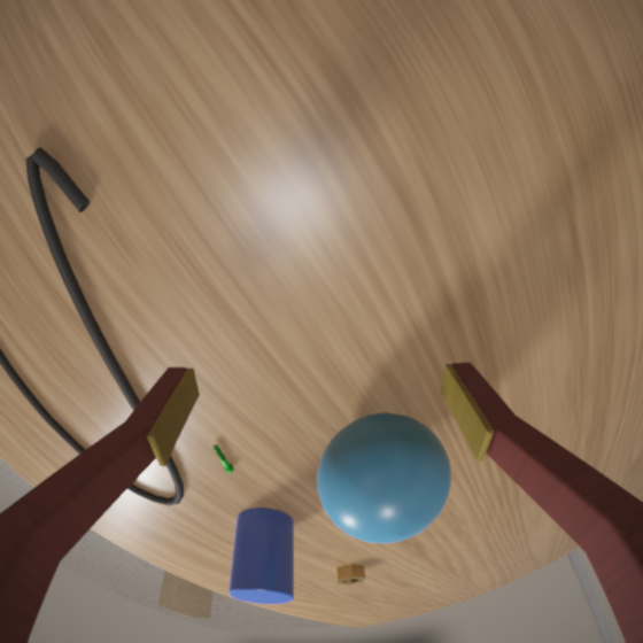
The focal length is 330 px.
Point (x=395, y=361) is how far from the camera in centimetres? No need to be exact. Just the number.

13

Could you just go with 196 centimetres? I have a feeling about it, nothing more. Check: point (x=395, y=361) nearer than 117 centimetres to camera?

Yes

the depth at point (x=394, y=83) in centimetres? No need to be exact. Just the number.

8

